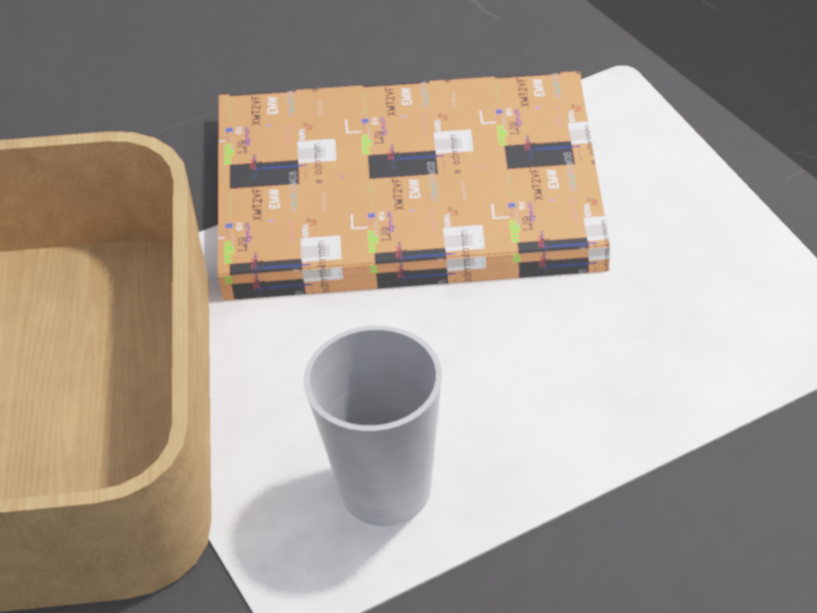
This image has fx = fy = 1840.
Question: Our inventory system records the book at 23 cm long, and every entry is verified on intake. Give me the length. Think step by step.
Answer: True span = 23.0 cm, as given
There's nothing to calculate: the length is 23.0 cm.
